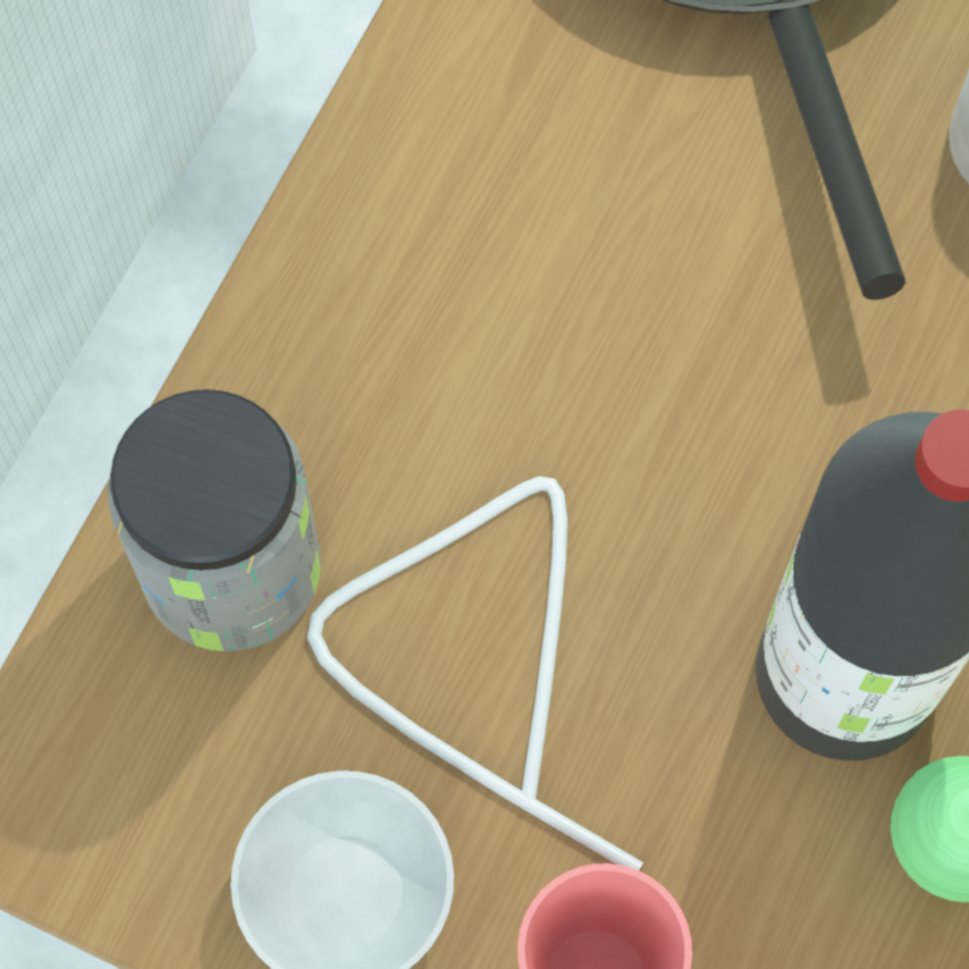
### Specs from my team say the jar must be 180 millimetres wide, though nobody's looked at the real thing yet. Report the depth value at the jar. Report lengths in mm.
1091 millimetres

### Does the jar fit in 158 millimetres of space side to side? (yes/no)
Yes

